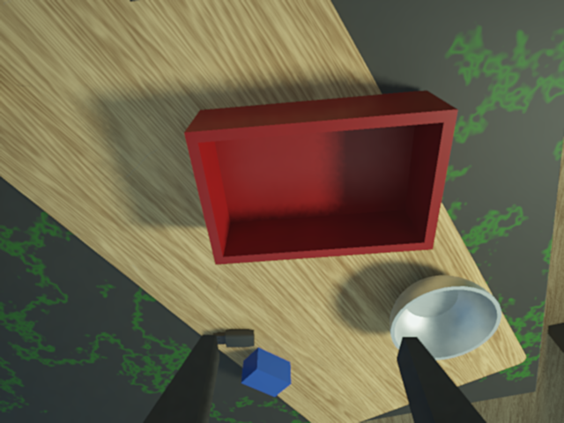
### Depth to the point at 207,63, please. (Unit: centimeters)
21

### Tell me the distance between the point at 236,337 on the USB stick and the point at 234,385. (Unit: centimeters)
9.7

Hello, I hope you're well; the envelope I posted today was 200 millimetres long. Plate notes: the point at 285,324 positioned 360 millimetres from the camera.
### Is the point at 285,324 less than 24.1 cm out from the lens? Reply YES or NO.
NO

